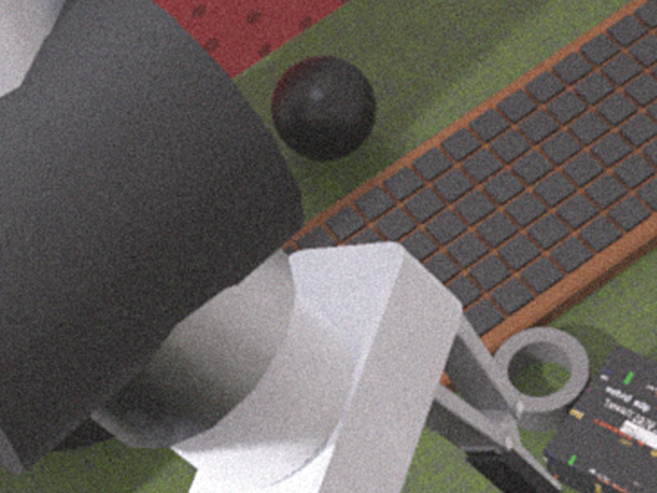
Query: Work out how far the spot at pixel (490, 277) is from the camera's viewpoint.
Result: 108.8 centimetres.
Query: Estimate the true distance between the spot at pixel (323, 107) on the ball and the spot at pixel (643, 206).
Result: 17.5 centimetres.
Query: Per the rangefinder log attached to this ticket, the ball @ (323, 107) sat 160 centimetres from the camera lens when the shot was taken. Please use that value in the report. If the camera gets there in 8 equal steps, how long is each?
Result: 20 centimetres.
